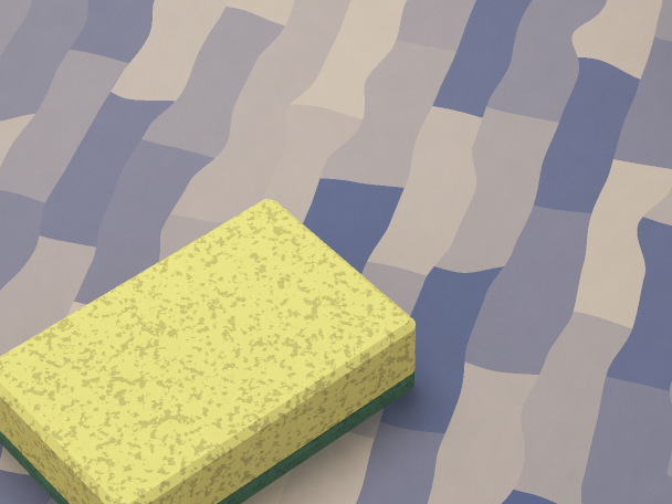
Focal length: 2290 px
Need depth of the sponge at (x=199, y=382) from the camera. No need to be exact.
It's about 25 inches away.

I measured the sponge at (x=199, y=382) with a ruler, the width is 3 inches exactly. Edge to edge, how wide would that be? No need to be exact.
3 inches wide.

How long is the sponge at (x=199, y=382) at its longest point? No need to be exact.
It's 5 inches long.

